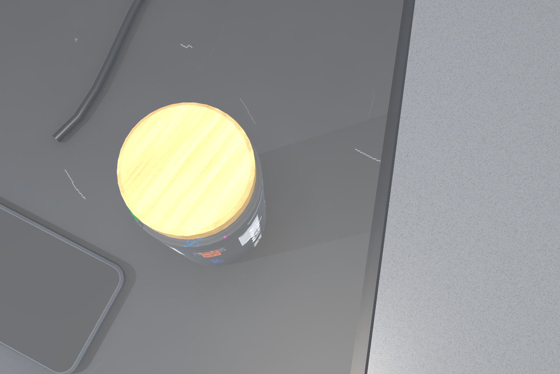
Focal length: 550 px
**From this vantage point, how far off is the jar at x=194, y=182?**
22.7 centimeters

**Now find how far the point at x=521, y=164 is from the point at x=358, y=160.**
79.7 centimeters

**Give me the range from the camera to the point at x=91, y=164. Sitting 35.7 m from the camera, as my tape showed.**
About 35.7 centimeters, going by the photo. Is 35.7 m a typo?

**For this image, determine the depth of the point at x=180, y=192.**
22.6 centimeters

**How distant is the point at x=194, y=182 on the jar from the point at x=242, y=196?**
2.1 centimeters

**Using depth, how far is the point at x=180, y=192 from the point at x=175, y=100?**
15.6 centimeters

